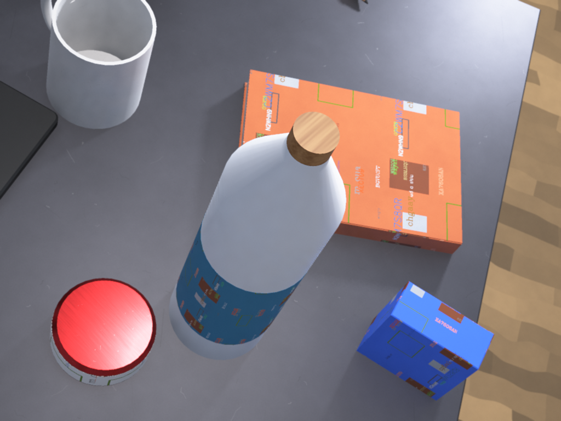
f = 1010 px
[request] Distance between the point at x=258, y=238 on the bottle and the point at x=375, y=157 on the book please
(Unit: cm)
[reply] 33.5 centimetres.
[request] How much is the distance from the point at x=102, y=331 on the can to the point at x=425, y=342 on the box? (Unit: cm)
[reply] 26.5 centimetres.
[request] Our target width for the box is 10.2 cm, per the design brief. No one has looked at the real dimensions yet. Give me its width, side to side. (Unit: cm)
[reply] 9.9 centimetres.
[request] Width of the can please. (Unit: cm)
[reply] 8.4 centimetres.
